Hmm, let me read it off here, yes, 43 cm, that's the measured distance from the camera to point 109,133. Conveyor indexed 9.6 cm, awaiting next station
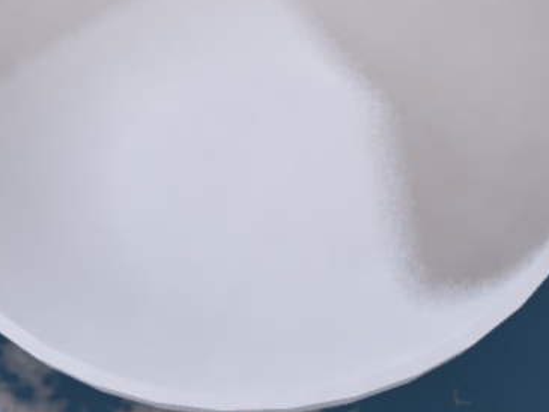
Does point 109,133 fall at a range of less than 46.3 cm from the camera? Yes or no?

Yes.

